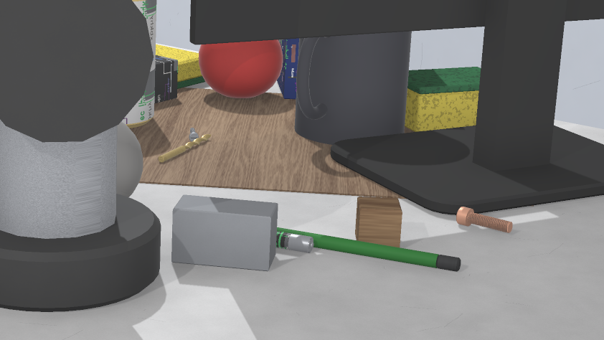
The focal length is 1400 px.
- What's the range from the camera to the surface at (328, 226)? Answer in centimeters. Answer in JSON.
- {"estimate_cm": 93.5}
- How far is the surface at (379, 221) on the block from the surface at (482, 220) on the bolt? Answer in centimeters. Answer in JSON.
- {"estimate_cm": 8.8}
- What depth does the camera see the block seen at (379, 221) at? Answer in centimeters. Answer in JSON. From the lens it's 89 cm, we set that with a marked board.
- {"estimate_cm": 89}
